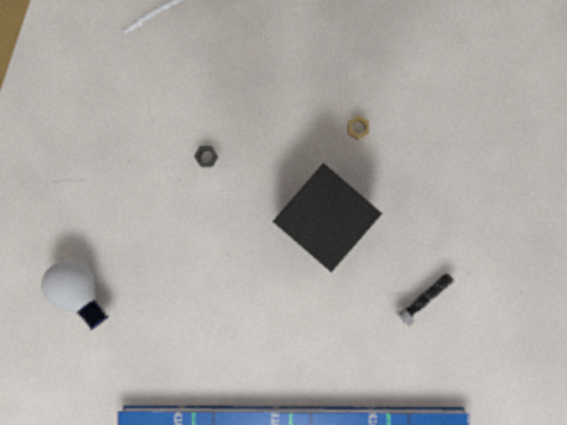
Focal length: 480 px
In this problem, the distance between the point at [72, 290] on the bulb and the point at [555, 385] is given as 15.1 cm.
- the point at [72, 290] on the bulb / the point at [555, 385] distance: 15.1 cm
